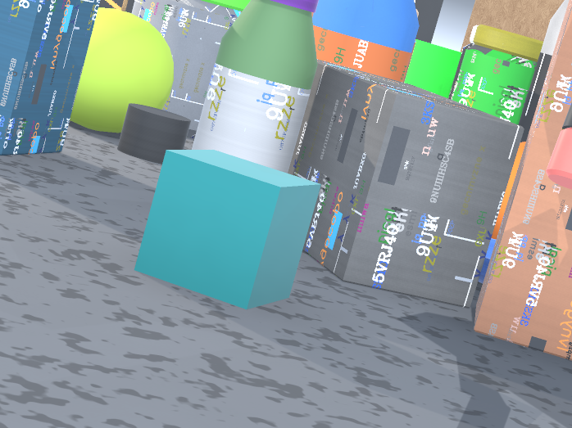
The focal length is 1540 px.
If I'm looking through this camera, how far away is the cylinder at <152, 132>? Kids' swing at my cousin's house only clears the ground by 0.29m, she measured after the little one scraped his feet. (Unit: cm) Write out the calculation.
True size: about 3.4 cm
Edges: (123, 126), (184, 143)
Size in pixels = sqrt((184 - 123)^2 + (143 - 126)^2) = 63 px
Distance from the camera = focal length * true size / size in pixels = 1540 * 3.4 / 63 = 83.1 cm
